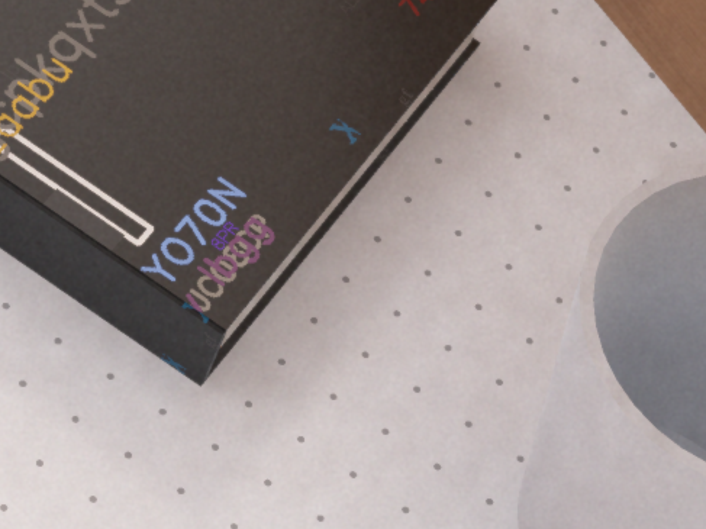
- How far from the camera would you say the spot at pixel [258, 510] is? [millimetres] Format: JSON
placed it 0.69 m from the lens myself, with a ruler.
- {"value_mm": 690}
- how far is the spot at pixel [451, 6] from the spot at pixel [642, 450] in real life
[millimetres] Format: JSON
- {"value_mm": 120}
